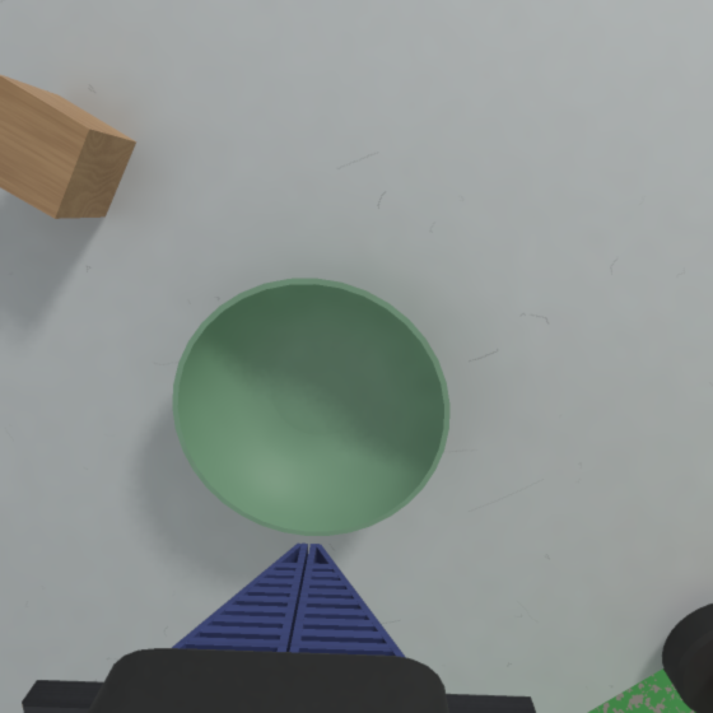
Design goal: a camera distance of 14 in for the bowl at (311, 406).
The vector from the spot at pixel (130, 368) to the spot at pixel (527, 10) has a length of 11.5 in.
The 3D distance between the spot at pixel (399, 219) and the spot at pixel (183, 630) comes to 12.9 in.
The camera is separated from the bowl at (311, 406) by 11.9 in.
